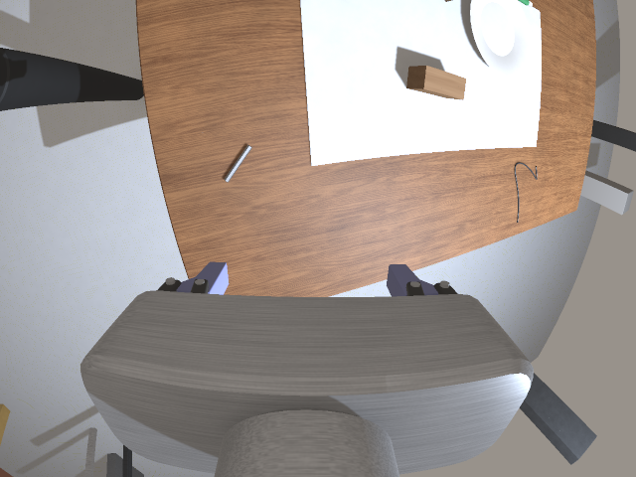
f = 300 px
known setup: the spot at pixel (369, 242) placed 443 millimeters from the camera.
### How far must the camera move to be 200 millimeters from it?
It works out to 243 millimeters.

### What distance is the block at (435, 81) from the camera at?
The depth is 323 millimeters.

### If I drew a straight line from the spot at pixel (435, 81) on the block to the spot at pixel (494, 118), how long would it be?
Straight line: 184 millimeters.

